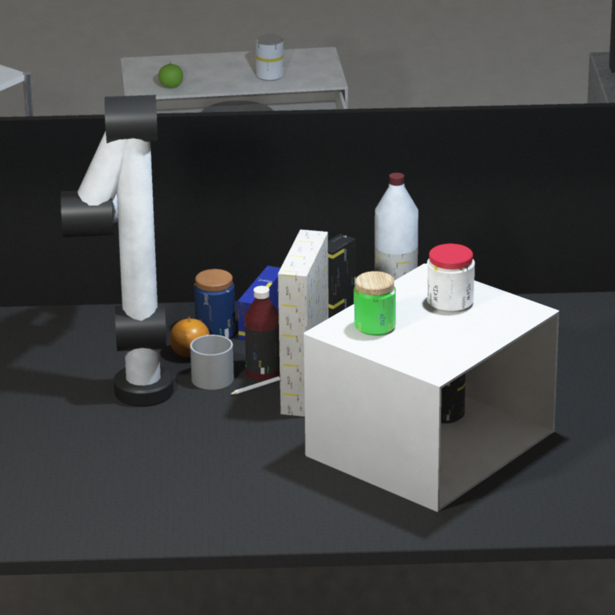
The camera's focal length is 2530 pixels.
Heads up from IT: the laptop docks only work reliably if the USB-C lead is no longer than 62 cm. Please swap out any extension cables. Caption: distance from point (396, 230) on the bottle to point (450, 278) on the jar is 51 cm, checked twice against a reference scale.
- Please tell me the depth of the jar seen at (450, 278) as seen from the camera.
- Roughly 494 cm
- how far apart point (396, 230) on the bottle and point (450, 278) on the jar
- 51 cm
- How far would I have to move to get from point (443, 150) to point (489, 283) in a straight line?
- Roughly 37 cm
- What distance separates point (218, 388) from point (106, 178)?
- Roughly 53 cm
